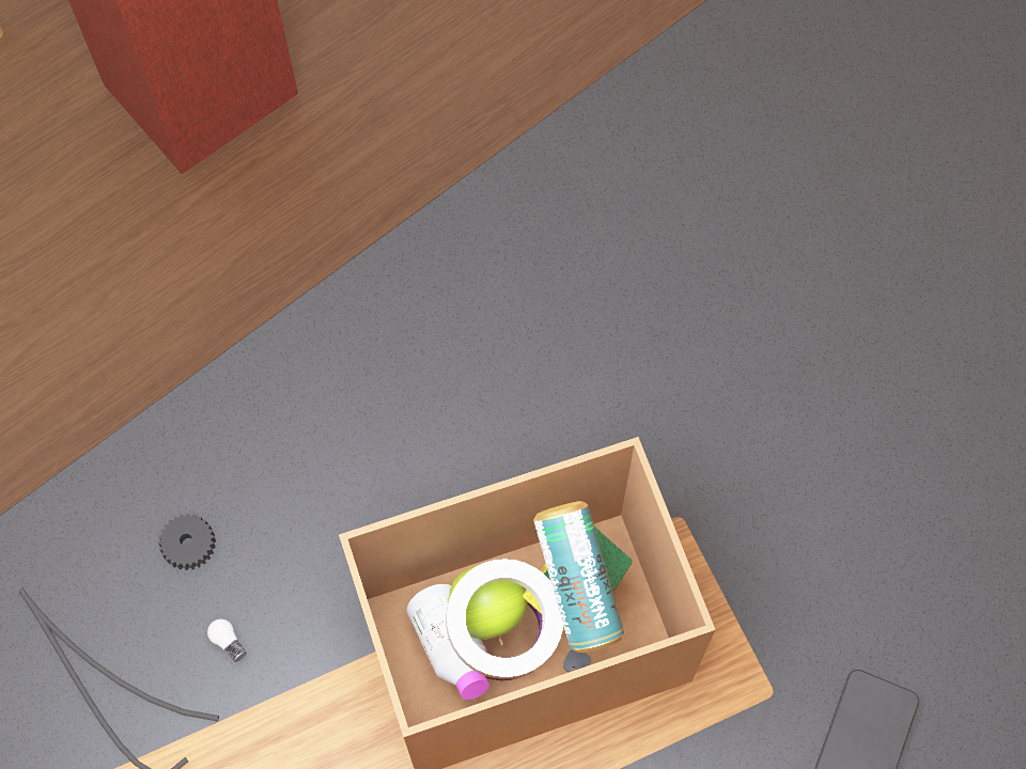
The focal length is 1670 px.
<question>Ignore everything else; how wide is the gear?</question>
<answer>I'd say 0.2 ft.</answer>
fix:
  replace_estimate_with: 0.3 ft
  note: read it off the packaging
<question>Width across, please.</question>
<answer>0.3 ft, as you mentioned.</answer>
